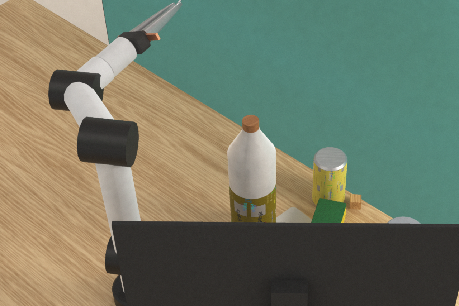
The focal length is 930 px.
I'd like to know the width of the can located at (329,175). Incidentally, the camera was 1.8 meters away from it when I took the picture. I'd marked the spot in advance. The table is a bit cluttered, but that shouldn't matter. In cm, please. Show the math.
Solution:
Depth = 180.0 cm (your figure)
Edge pixels: (313, 176), (345, 177)
Apparent size = sqrt((345 - 313)^2 + (177 - 176)^2) = 32 px
Real size = depth * apparent size / focal length = 180.0 * 32 / 930 = 6.2 cm
